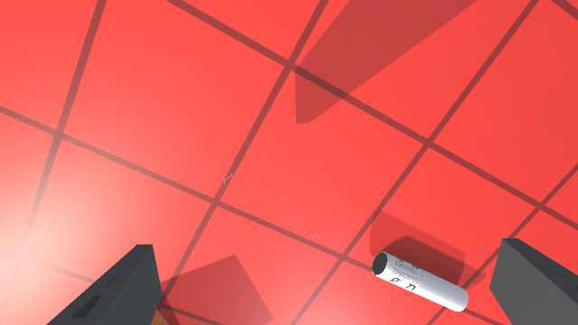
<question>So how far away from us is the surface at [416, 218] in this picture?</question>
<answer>15cm.</answer>
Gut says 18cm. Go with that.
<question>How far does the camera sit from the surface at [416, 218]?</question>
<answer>15cm.</answer>
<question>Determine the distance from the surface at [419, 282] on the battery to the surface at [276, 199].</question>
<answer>7cm.</answer>
